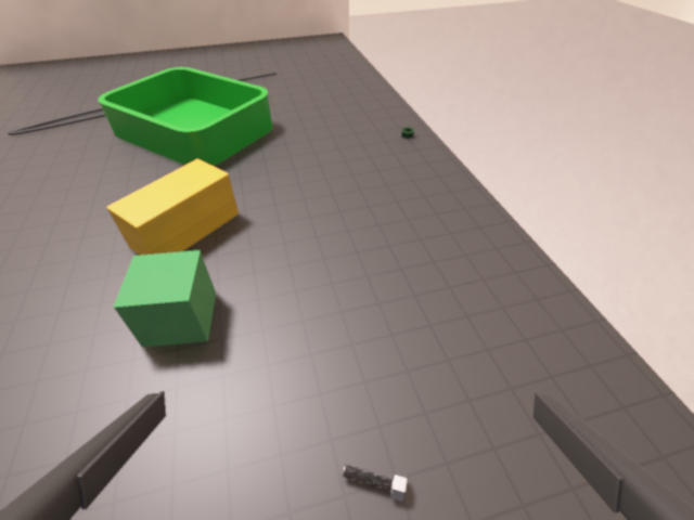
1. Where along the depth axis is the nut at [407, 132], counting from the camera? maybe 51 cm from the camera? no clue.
40.3 cm
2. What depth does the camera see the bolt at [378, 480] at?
17.4 cm
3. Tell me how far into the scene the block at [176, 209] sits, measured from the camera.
27 cm
